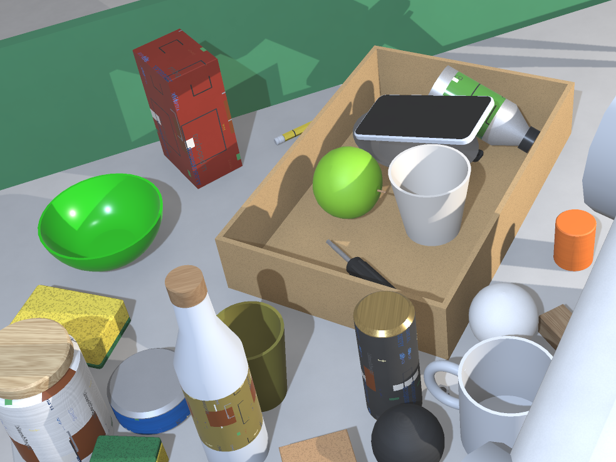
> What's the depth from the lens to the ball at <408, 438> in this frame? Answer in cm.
81.1 cm
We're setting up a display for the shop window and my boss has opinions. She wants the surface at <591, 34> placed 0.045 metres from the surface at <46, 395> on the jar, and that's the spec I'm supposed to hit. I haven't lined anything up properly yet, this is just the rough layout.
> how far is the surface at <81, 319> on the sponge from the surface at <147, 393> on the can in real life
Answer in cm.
13.4 cm
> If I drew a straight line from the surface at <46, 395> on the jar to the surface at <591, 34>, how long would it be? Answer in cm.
88.5 cm
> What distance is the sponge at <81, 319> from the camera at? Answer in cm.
100 cm
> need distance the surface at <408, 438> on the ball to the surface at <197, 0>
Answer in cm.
67.3 cm
